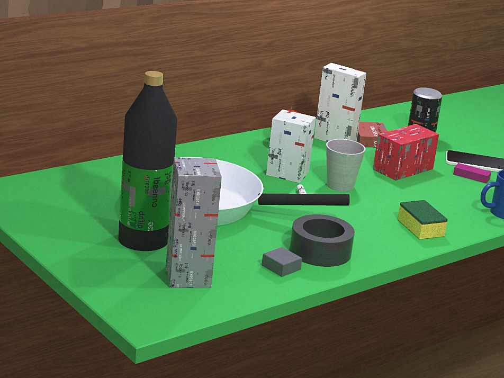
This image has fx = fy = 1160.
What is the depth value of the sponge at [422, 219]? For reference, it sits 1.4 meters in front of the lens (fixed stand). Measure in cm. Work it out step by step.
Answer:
Depth = 140.0 cm (your figure)
Answer: 140.0 cm
